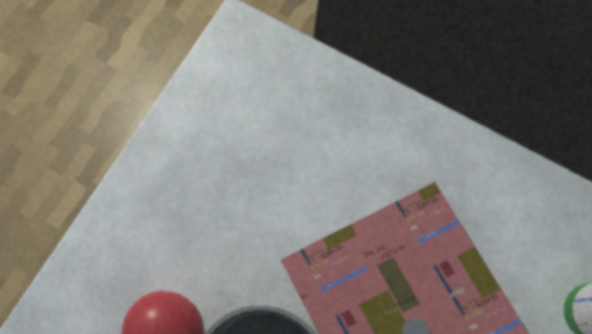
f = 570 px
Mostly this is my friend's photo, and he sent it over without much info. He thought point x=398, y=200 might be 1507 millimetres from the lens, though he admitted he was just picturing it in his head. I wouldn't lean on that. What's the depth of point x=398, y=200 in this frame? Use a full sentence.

Point x=398, y=200 is at a depth of 496 millimetres.

